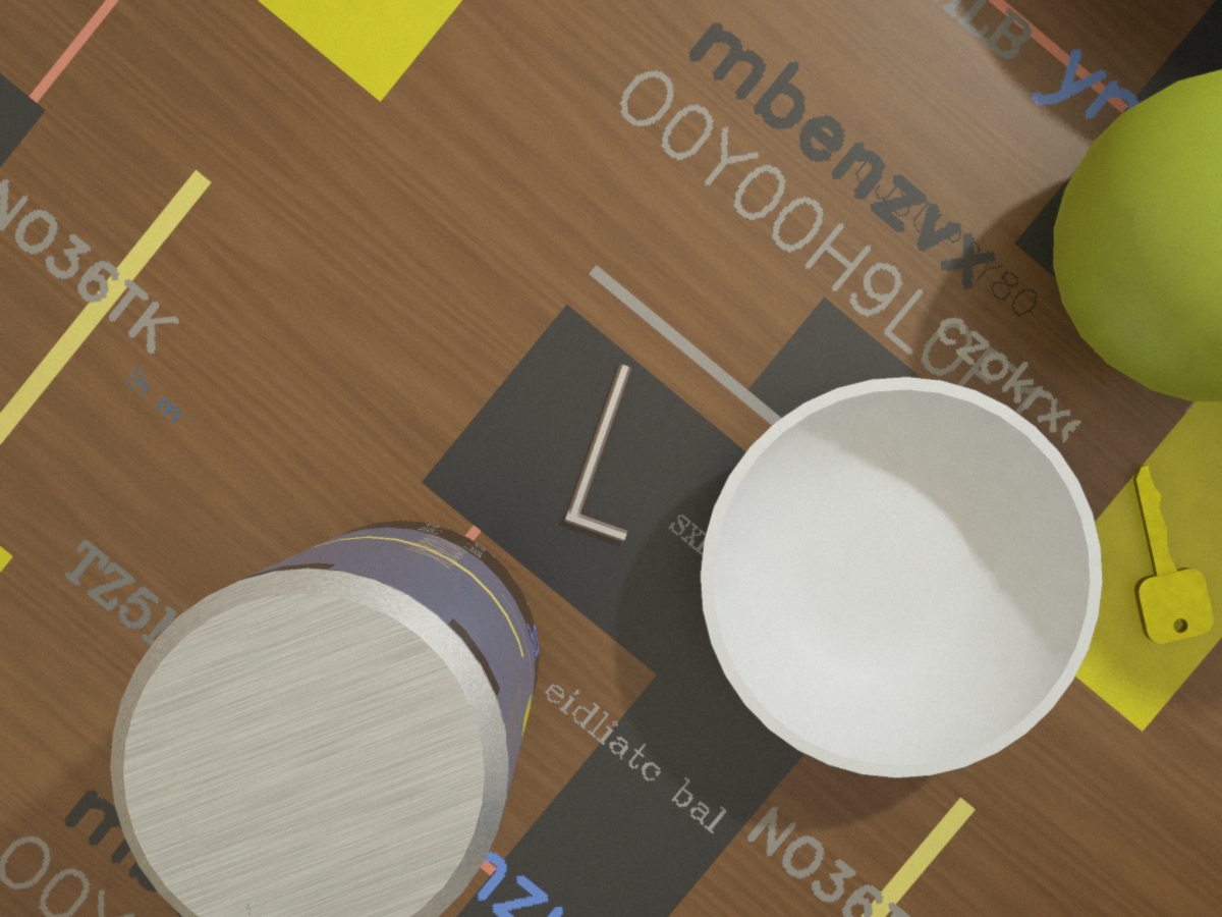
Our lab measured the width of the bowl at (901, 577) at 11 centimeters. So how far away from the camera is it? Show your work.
Actual size = 11.0 cm (from the question)
Opposite edges: (707, 625), (1095, 528)
Apparent size = √((1095 − 707)² + (625 − 528)²) = 400 px
Focal length ≈ 1200 px
Depth = focal length × actual size ÷ apparent size = 1200 × 11.0 ÷ 400 = 33.0 cm
